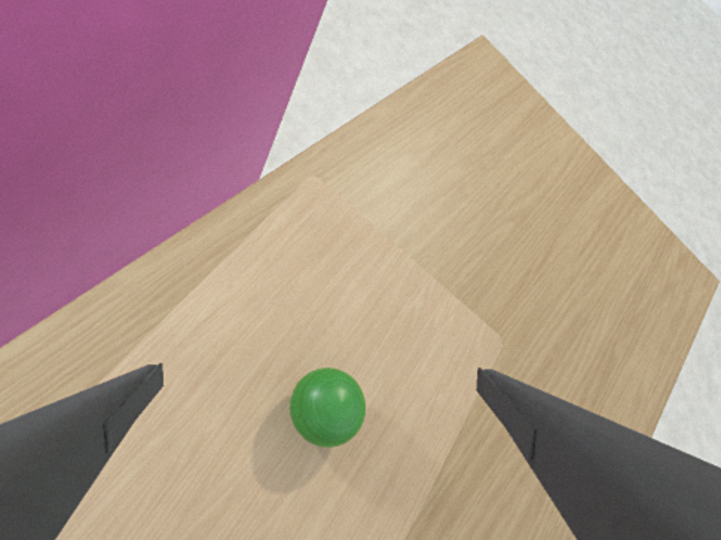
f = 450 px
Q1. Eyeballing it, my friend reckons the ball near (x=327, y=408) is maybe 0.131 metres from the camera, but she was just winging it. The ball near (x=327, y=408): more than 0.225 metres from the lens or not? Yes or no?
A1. Yes.

